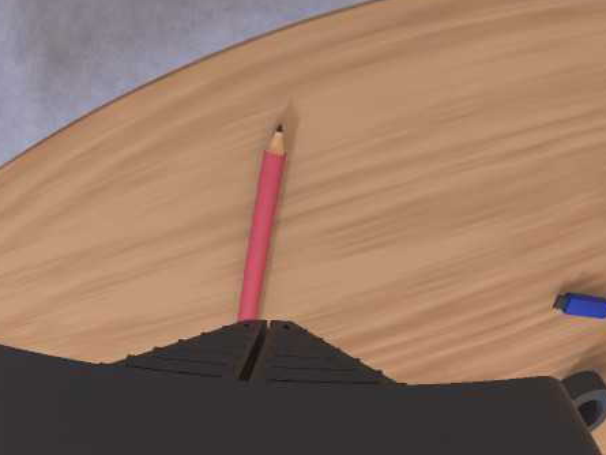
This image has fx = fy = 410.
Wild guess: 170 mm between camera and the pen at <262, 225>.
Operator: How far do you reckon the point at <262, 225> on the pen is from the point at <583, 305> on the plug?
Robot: approx. 175 mm
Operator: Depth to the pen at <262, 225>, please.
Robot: approx. 175 mm
